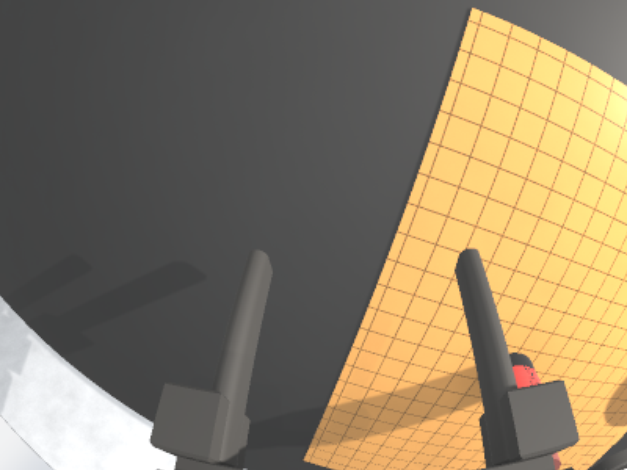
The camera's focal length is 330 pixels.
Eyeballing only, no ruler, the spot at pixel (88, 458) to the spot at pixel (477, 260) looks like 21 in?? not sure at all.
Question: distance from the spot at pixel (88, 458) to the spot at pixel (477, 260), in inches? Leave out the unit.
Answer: 28.2

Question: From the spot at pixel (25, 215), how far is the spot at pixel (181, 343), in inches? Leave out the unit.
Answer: 10.2

